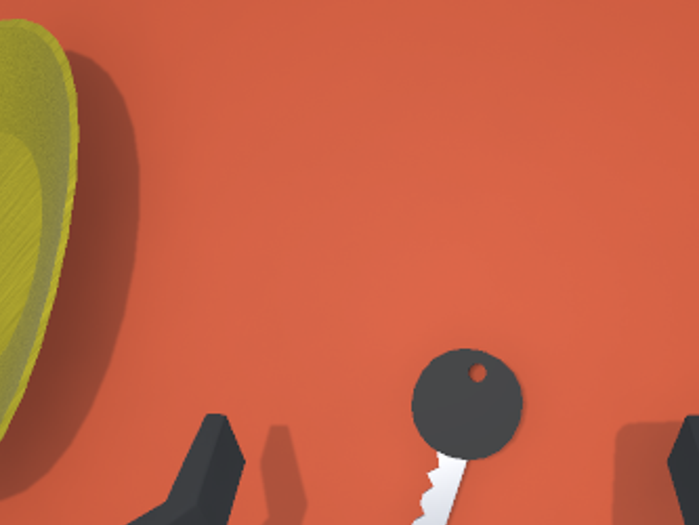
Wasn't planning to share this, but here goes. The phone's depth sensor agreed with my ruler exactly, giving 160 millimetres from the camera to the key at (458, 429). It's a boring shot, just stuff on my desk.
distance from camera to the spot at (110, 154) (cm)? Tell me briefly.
22.9cm.

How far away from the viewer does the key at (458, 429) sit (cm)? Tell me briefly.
Depth: 16cm.

